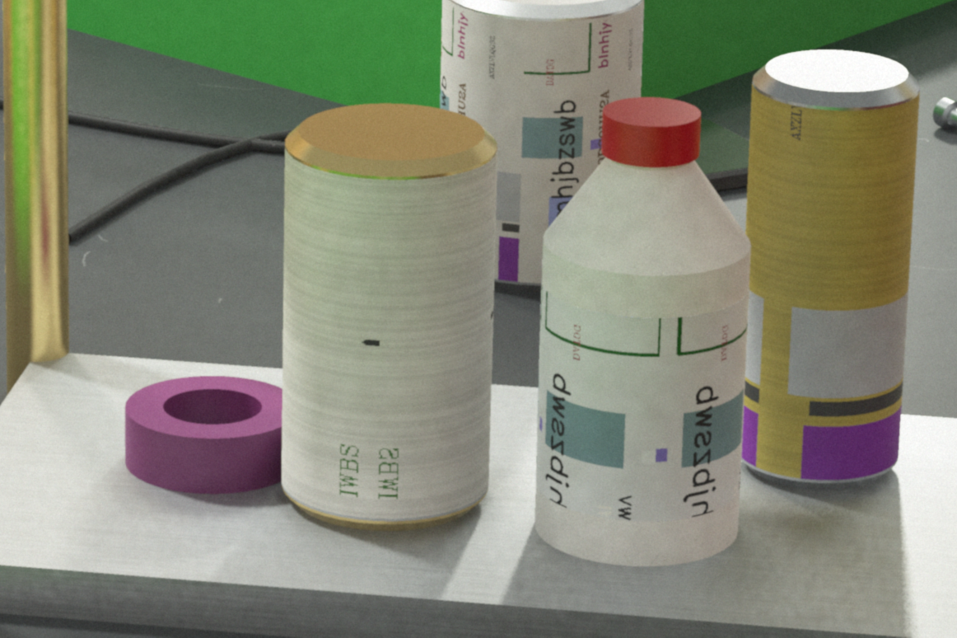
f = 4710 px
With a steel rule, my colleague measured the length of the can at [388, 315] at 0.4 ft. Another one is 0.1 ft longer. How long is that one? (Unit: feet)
Going by the figure you gave, it's 0.5 ft.
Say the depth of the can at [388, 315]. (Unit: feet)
4.3 ft.
